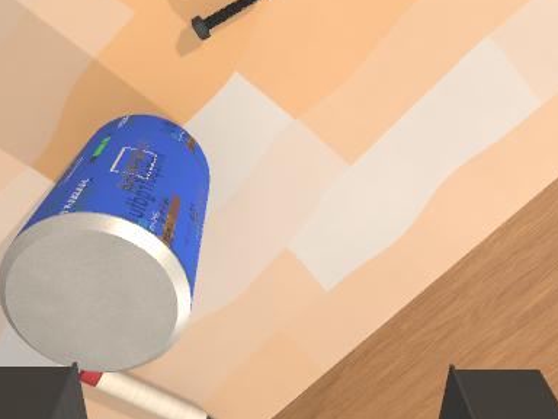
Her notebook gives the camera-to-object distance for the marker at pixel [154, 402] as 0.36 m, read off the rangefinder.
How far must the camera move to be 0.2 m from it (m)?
0.16 m.
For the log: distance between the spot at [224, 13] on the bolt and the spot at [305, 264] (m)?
0.143 m.
